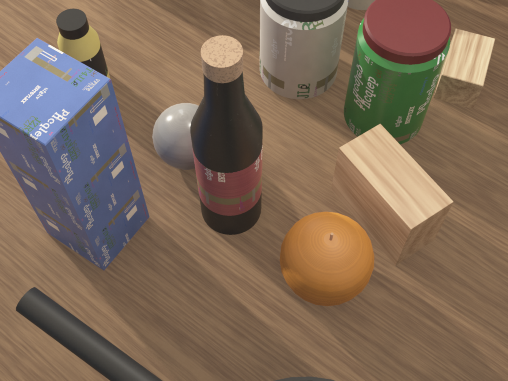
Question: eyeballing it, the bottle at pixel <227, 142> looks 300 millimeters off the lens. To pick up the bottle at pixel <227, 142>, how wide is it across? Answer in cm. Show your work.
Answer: Distance ~ 55.9 cm
Opposite edges: (191, 135), (262, 135)
Size in pixels = 262 - 191 = 71 px
Focal length ~ 690 px
Real size = distance * size in pixels / focal length = 55.9 * 71 / 690 = 5.8 cm
